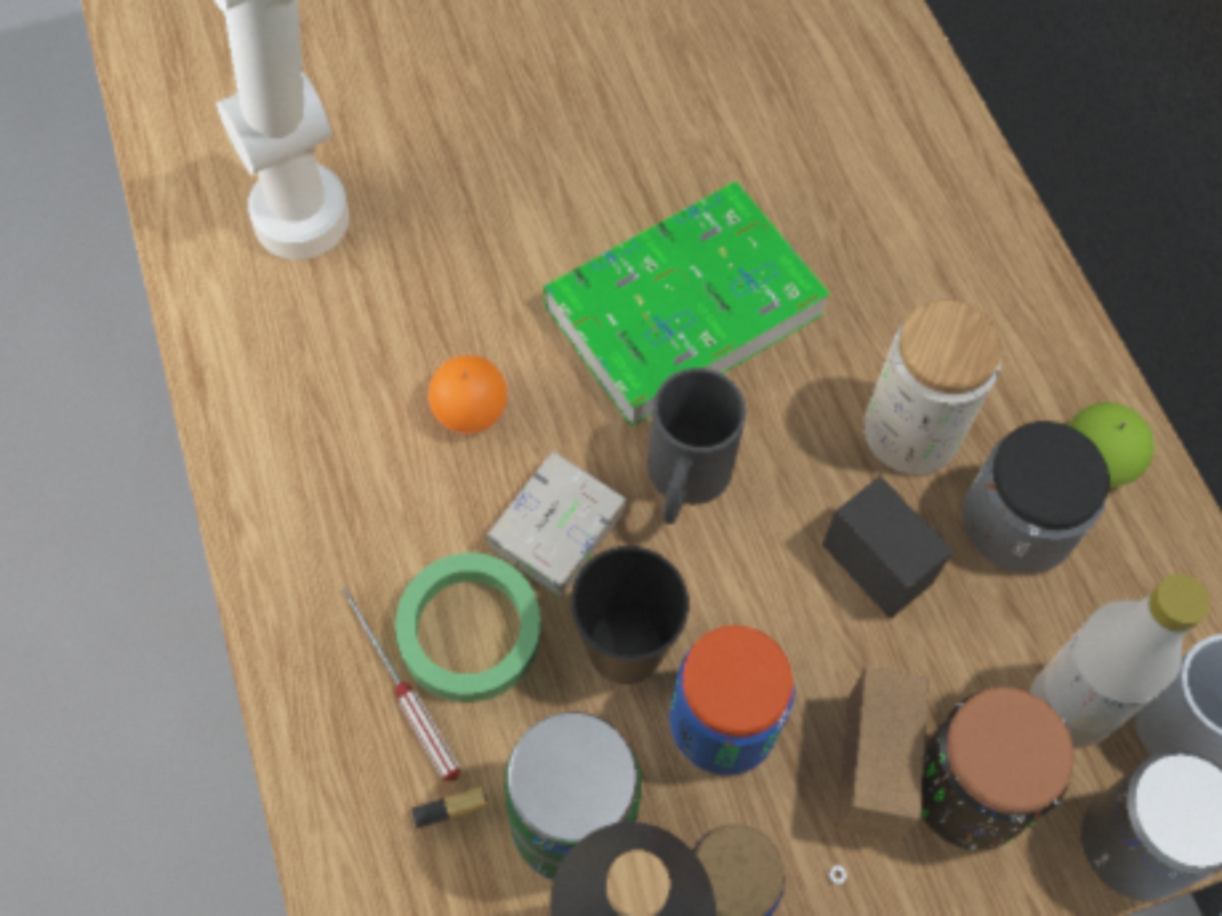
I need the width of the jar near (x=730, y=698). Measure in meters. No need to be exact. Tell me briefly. That'd be about 0.08 m.
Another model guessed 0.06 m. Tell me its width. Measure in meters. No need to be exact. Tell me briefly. Roughly 0.08 m.
